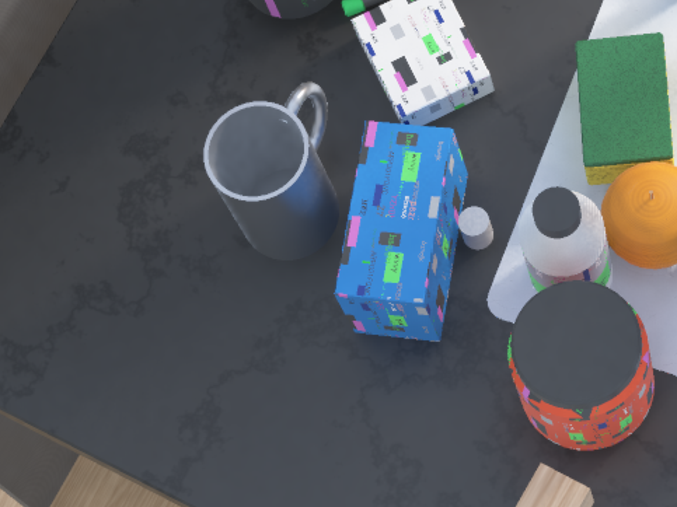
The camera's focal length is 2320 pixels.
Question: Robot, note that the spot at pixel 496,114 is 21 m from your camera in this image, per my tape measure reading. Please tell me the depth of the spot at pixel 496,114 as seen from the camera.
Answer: Roughly 1.61 m. The 21 m figure must have the wrong number or unit.

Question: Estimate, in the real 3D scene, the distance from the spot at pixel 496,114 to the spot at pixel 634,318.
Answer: 0.24 m

